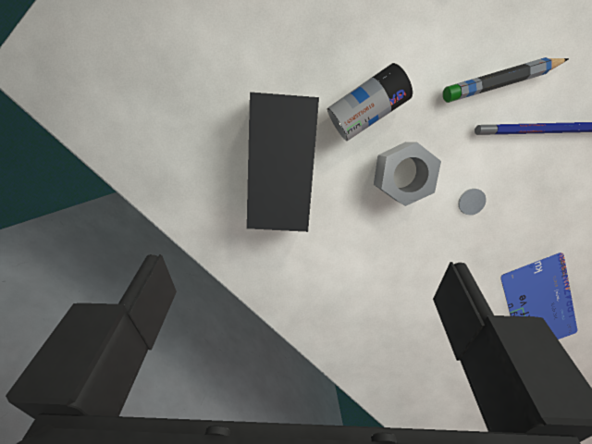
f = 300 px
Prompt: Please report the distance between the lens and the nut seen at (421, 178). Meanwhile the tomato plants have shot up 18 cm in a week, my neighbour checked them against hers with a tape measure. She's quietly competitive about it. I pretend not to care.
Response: 21.7 cm.

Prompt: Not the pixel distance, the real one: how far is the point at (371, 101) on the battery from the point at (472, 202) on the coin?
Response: 11.8 cm.

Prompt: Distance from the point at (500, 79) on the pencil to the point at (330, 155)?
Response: 12.4 cm.

